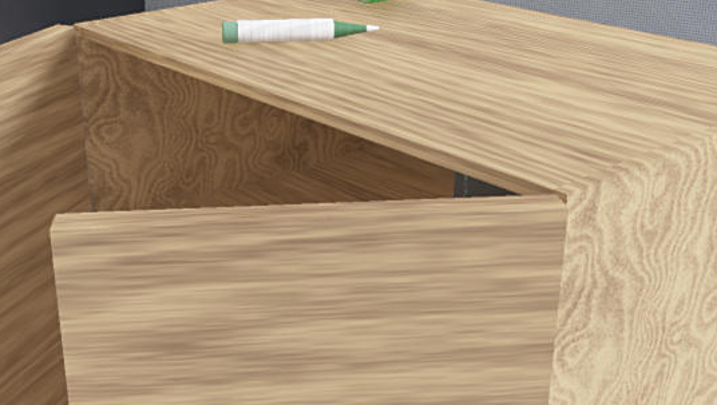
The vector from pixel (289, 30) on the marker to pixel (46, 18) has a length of 348.1 centimeters.
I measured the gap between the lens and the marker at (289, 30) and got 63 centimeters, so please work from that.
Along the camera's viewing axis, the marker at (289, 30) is 63 centimeters out.
